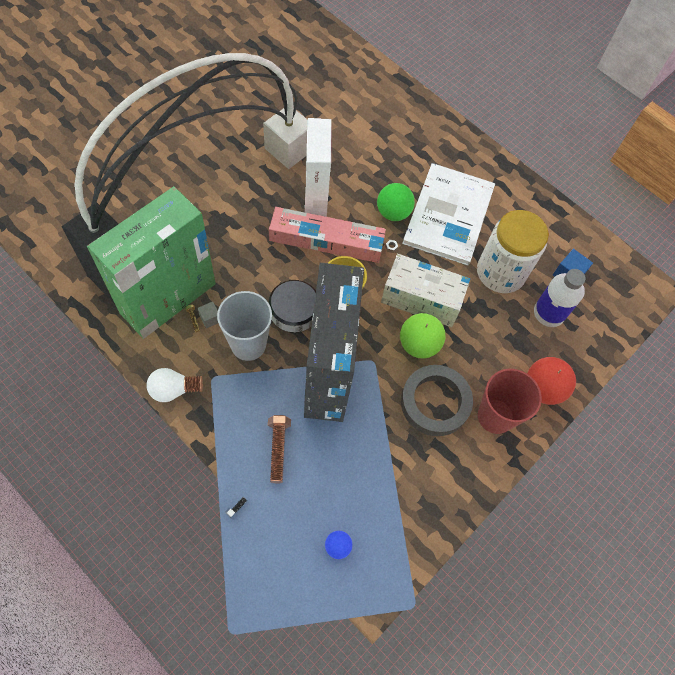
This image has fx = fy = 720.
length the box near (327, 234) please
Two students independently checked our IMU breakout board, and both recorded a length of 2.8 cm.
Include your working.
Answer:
Distance ≈ 123.4 cm
Edges: (270, 223), (382, 245)
Size in the image = √((382 - 270)² + (245 - 223)²) = 114 px
Physical size = distance × size in the image / focal length = 123.4 × 114 / 720 = 19.5 cm
